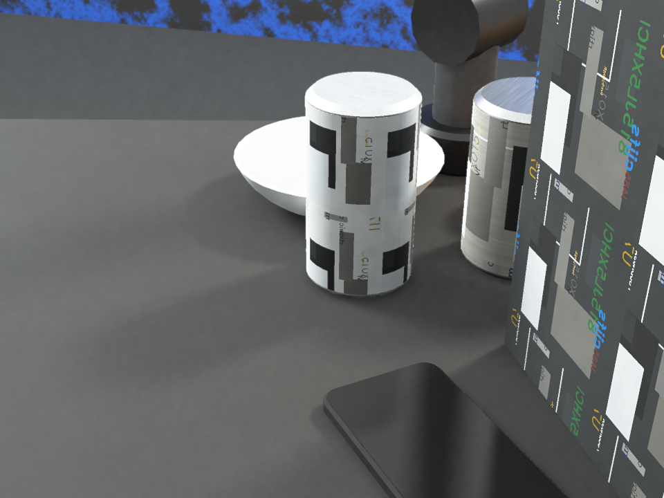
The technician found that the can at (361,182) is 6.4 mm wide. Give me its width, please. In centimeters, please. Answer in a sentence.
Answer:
Roughly 6.4cm. The 6.4 mm figure must have the wrong number or unit.
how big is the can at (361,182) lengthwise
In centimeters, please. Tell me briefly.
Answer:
Roughly 13.3cm.
